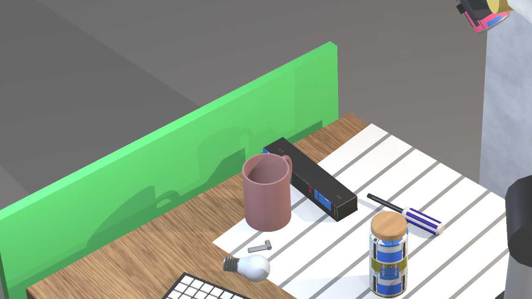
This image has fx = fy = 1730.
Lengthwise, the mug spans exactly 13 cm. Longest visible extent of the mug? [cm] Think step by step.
Real size ≈ 13.0 cm (as stated)
So the length is 13.0 cm.
